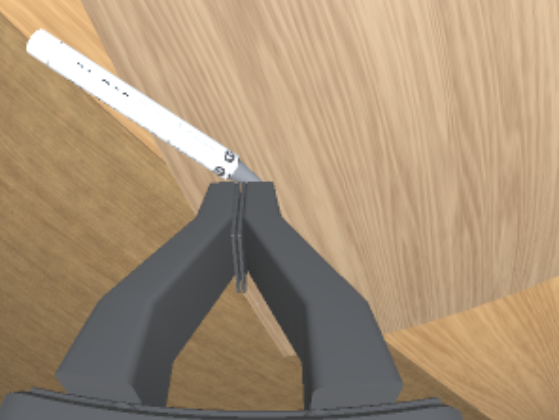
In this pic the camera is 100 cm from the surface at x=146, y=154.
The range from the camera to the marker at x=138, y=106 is 14 cm.
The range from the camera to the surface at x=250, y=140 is 16 cm.
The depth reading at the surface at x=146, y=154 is 100 cm.
